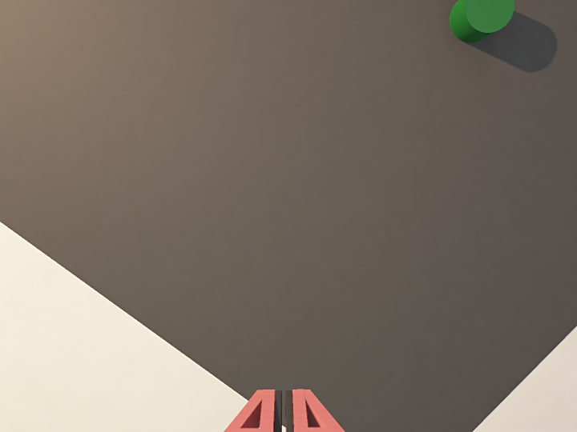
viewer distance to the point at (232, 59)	19.8 cm
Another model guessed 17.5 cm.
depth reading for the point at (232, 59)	19.8 cm
